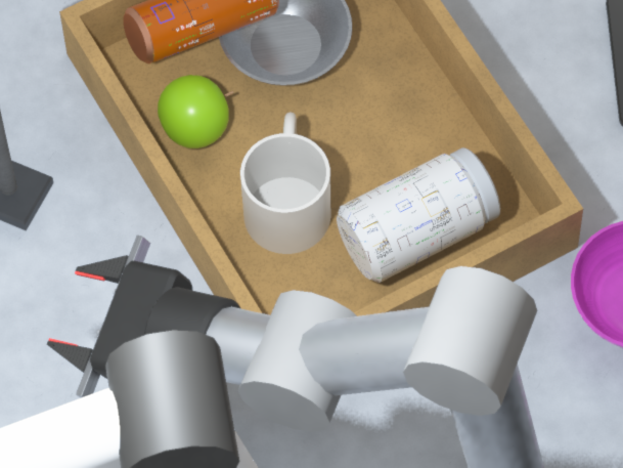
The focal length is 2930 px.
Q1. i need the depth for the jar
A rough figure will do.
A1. Approximately 2.5 m

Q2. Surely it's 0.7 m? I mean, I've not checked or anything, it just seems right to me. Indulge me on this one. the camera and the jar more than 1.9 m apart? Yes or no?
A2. Yes

